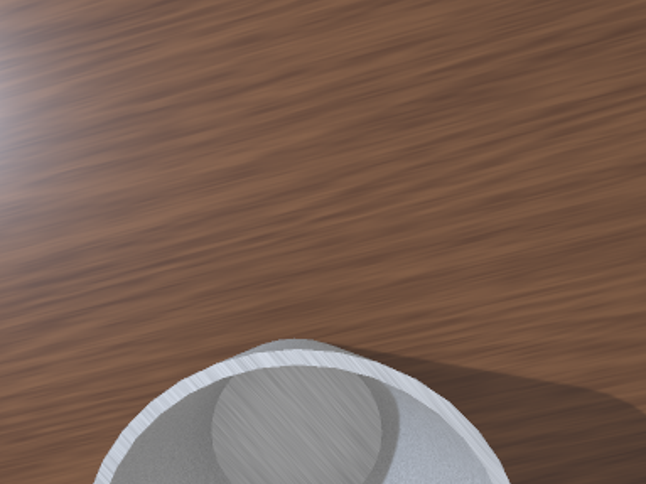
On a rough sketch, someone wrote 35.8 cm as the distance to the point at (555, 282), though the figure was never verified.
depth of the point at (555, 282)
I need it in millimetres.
It's about 186 mm away.

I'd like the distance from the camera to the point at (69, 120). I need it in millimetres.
The camera is 176 mm from the point at (69, 120).

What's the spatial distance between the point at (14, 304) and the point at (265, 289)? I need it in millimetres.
I'd say 83 mm.

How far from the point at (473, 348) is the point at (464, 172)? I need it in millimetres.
55 mm

